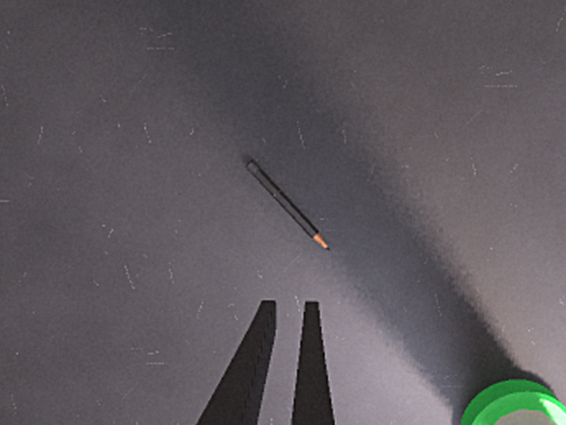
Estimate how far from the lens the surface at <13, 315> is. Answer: Looks like 37.3 cm.
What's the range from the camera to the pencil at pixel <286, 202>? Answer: It's 33.4 cm away.
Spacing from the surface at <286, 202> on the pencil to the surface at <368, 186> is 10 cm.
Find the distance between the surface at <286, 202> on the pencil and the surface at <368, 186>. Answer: The stated value is 10 cm.
